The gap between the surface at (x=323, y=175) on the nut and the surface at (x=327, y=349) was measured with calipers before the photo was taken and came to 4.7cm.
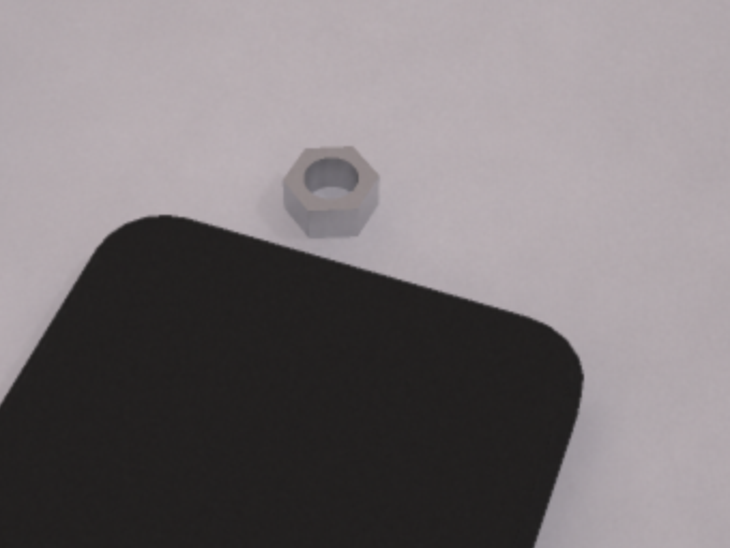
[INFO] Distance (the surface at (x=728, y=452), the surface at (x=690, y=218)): 5.2cm
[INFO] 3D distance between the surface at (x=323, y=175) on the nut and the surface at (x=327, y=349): 4.7cm
